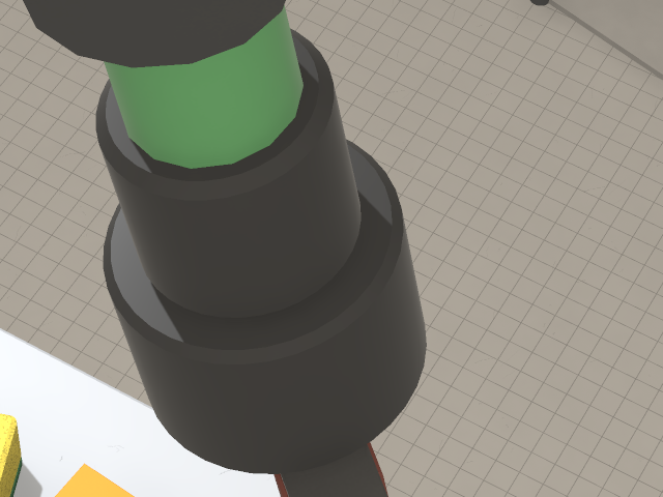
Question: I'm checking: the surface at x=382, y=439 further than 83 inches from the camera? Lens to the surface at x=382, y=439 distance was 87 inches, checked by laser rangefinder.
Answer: Yes

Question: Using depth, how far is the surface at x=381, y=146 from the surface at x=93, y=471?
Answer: 54 inches

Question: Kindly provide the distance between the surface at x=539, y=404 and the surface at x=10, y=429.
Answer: 48 inches

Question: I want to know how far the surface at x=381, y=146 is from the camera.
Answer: 95 inches

